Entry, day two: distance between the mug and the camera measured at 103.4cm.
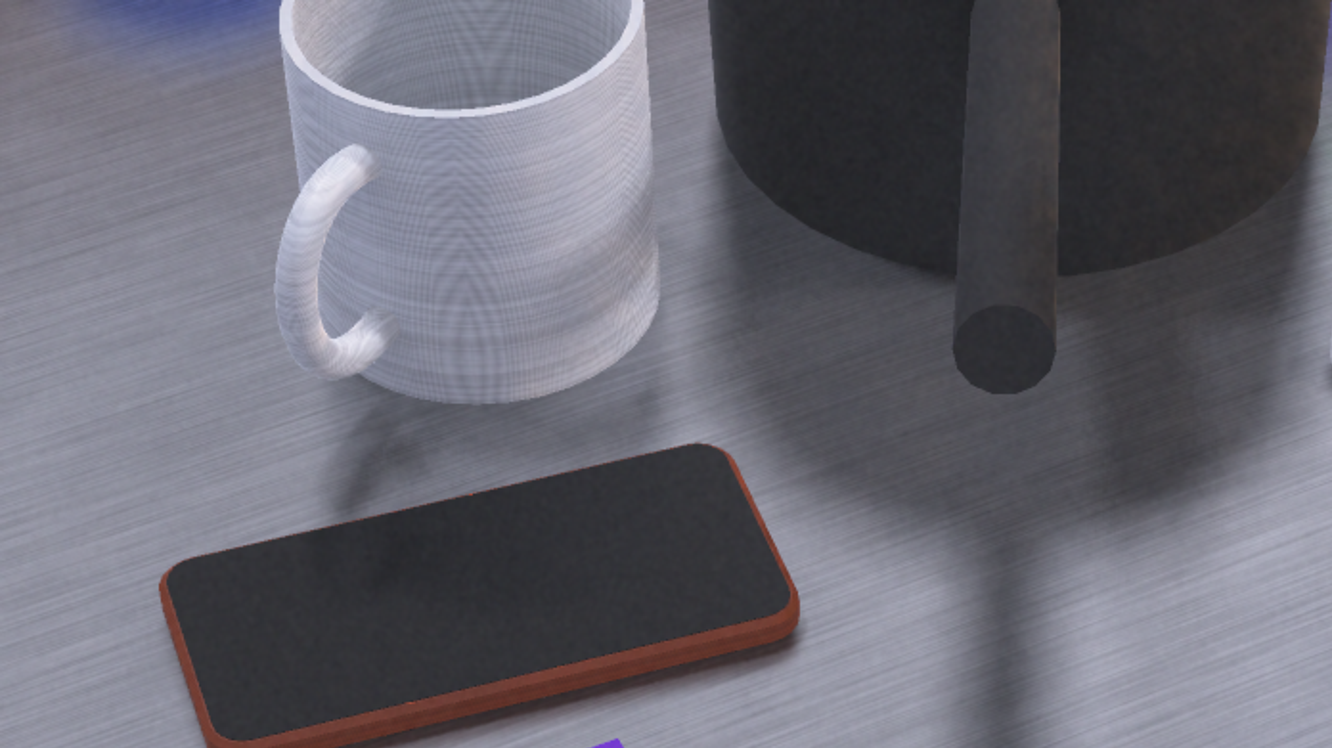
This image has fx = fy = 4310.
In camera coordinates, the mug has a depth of 103.4cm.
